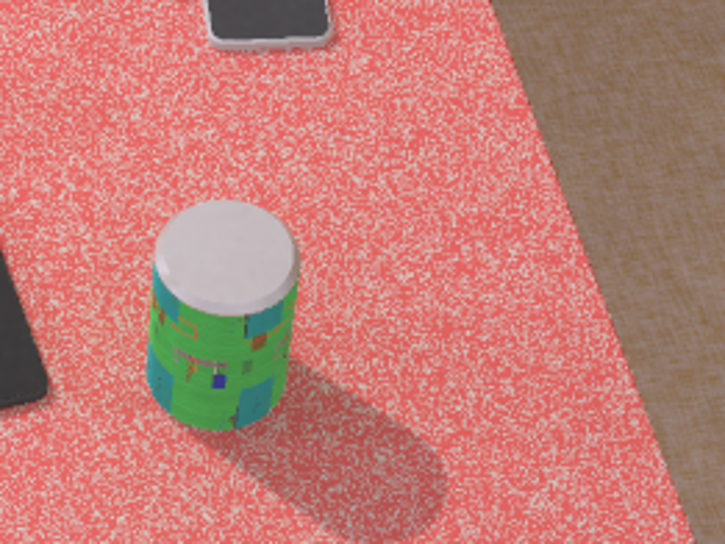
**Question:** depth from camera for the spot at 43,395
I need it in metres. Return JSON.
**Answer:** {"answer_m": 1.64}

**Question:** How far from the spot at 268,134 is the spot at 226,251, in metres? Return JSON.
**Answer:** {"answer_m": 0.2}

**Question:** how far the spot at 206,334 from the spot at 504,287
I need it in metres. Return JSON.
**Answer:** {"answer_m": 0.21}

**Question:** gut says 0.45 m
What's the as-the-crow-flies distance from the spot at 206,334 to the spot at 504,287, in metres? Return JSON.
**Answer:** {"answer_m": 0.21}

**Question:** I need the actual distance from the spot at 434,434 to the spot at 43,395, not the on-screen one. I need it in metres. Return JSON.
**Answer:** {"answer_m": 0.21}

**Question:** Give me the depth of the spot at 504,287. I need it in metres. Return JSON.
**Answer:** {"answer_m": 1.71}

